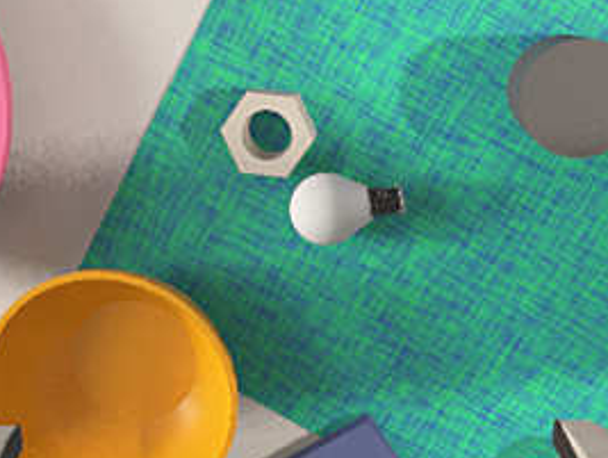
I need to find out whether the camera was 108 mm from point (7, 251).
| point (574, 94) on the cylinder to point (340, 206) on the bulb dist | 95 mm |
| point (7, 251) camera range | 373 mm |
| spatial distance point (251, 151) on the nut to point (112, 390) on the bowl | 131 mm |
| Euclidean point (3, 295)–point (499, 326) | 220 mm |
